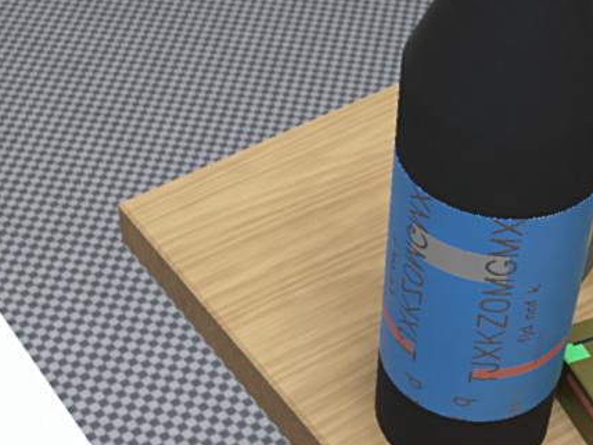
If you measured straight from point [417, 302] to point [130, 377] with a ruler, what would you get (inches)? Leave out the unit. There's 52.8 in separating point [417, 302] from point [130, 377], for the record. 52.8
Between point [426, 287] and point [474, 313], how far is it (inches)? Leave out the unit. 0.8
